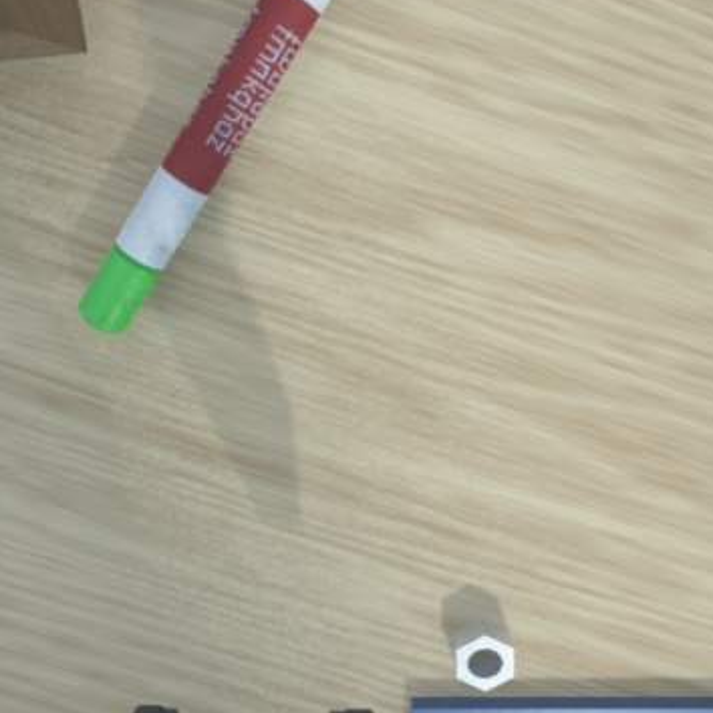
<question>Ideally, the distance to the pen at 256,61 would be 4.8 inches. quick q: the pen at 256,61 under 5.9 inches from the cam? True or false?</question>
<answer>True.</answer>
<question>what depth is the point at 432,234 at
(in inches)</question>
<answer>Somewhere near 4.6 inches.</answer>
